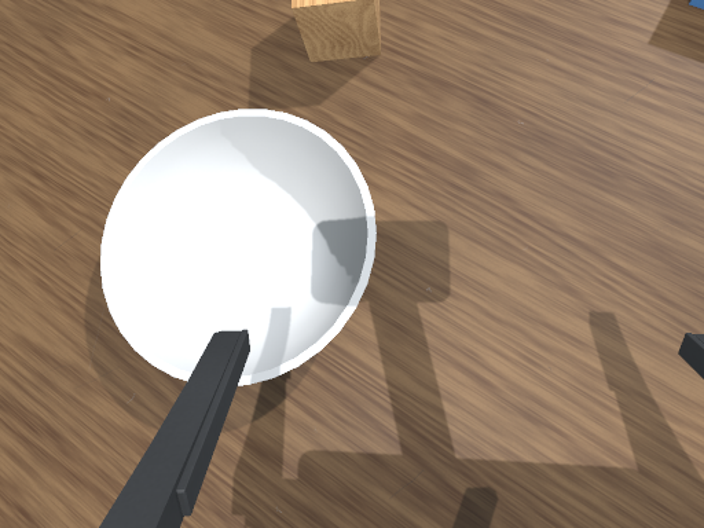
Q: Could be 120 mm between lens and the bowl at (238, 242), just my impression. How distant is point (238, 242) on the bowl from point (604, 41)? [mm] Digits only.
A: 172
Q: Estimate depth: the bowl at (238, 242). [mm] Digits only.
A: 188
